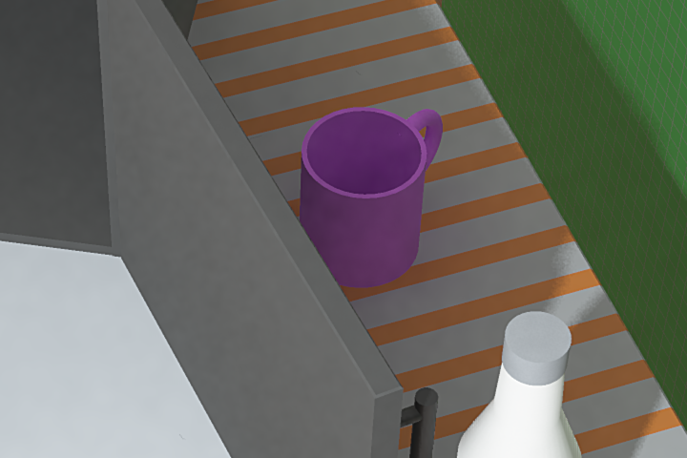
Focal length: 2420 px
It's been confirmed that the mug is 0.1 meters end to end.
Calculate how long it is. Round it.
0.1 meters
